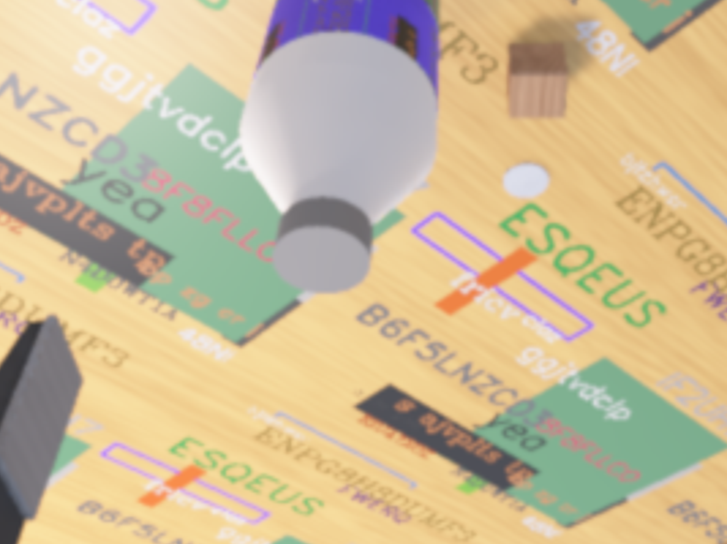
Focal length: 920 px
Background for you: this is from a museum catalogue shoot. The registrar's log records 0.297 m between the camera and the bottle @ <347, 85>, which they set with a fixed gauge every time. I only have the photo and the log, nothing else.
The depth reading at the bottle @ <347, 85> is 0.297 m.
